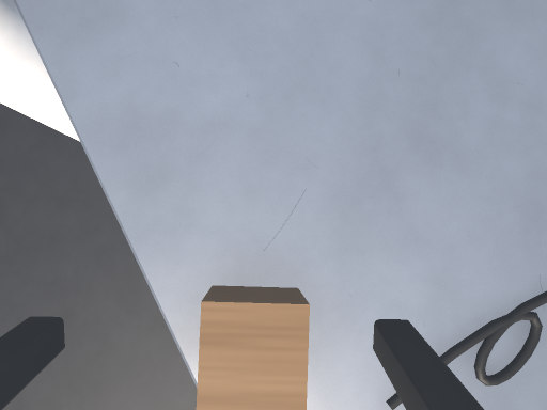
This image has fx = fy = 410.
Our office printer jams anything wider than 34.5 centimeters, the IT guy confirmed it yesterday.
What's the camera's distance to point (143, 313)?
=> It's roughly 101.3 centimeters from the lens.
